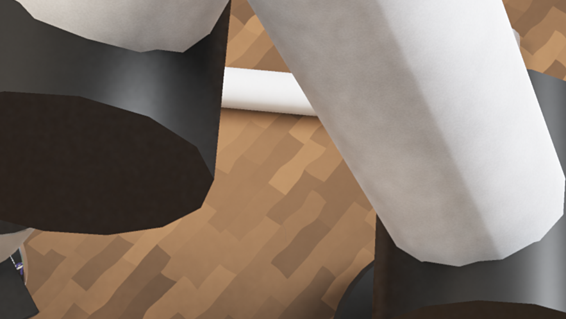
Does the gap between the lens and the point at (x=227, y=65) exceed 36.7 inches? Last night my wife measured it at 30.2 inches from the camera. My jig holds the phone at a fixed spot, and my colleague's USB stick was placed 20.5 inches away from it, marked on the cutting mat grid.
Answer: Nope
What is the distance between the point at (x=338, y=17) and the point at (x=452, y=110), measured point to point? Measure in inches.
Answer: 2.5 inches
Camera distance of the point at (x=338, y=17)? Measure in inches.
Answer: 15.2 inches
